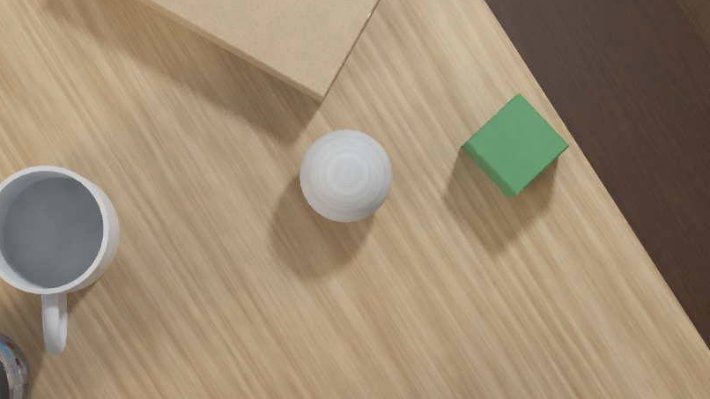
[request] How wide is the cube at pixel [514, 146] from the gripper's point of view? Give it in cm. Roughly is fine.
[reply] 5 centimeters.
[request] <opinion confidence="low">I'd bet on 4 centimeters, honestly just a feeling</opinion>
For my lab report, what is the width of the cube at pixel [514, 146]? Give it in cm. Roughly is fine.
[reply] 5 centimeters.
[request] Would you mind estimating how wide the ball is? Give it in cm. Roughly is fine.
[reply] 6 centimeters.
